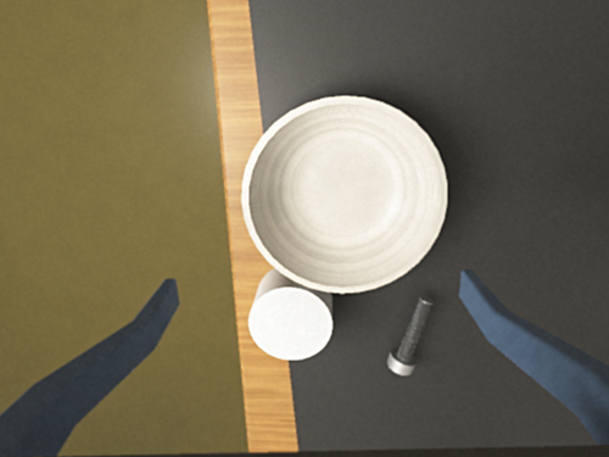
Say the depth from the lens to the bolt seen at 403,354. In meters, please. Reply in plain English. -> 0.245 m.
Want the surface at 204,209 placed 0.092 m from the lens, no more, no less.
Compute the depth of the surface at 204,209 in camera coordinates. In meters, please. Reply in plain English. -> That's 1.042 m.
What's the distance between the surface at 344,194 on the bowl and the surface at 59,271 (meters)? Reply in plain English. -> The distance is about 1.122 m.
